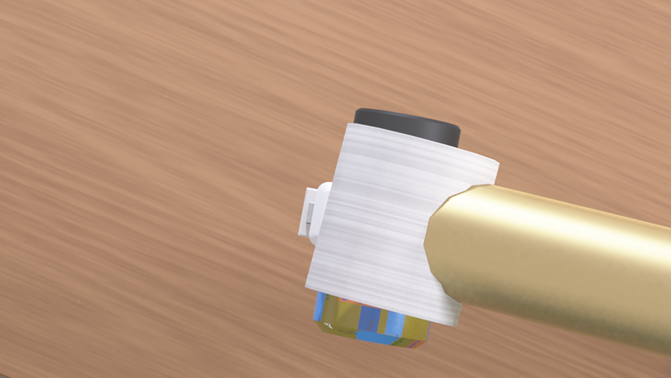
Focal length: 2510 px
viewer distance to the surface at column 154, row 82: 6 ft
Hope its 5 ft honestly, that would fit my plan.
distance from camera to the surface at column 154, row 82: 6 ft
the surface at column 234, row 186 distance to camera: 6 ft
